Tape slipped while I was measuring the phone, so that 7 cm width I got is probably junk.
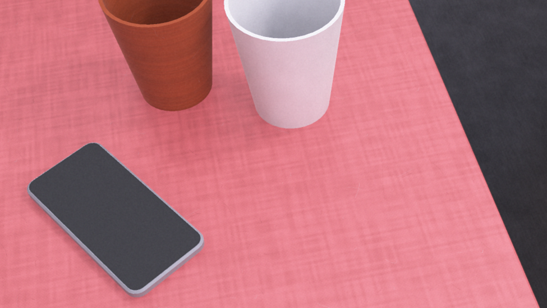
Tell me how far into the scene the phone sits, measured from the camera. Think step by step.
True span ≈ 7.0 cm
Opposite edges: (83, 249), (146, 185)
Apparent span = √((146 - 83)² + (249 - 185)²) = 90 px
Focal length ≈ 860 px
Distance = focal length · true span / apparent span = 860 · 7.0 / 90 = 66.9 cm
